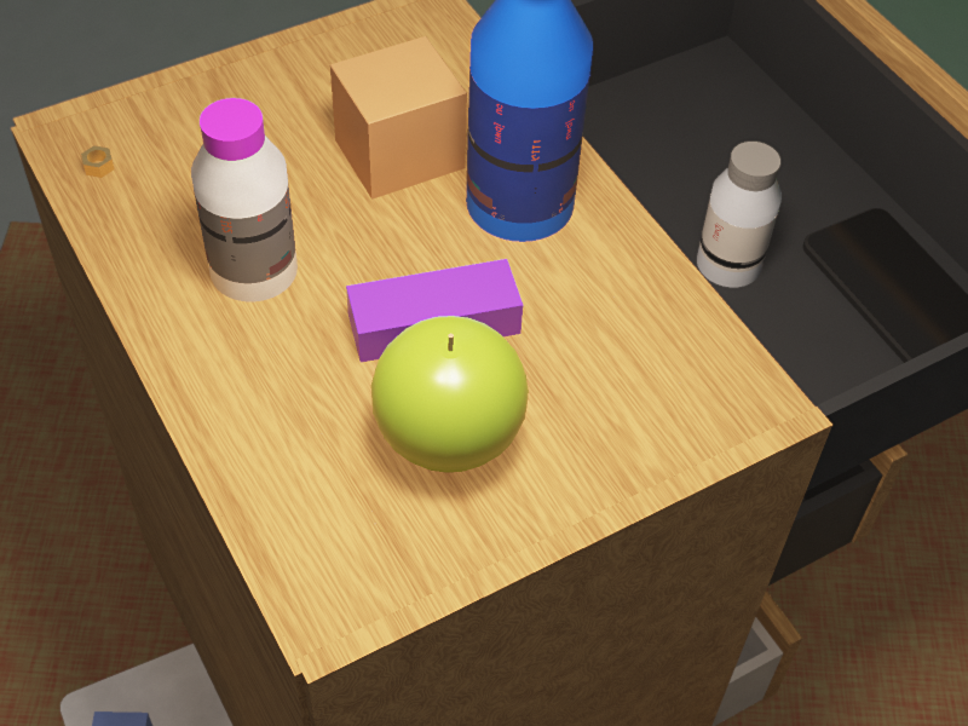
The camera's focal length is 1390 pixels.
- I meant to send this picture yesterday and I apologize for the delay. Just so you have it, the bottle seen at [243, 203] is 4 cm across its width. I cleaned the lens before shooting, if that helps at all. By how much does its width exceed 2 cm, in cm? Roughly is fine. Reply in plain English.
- It works out to 2 cm.
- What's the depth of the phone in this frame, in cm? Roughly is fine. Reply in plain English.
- The depth is 80 cm.
